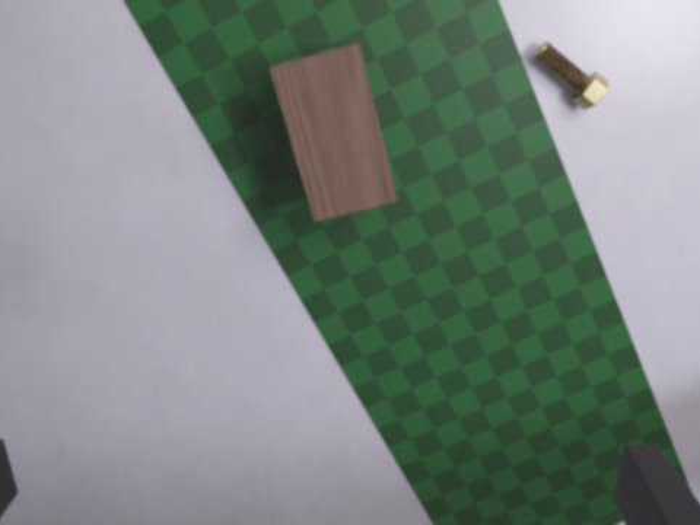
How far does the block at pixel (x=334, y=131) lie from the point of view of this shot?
Around 35 centimeters
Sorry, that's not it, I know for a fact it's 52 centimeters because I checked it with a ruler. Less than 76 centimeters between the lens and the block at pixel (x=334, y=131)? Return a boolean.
True
